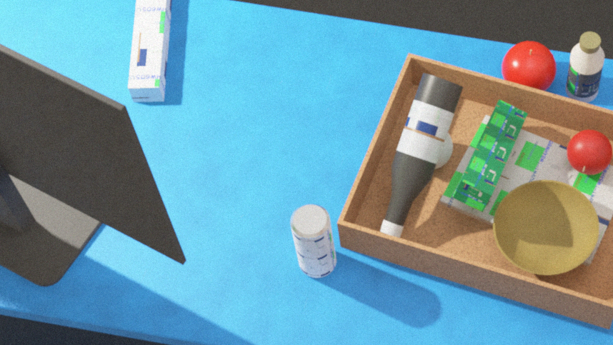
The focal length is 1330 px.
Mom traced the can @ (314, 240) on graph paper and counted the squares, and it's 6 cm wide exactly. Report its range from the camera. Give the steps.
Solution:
Physical span: about 6.0 cm, as given
Opposite edges: (295, 244), (332, 236)
Span in the image = sqrt((332 - 295)^2 + (244 - 236)^2) = 38 px
Depth = focal length * physical span / span in the image = 1330 * 6.0 / 38 = 210.0 cm
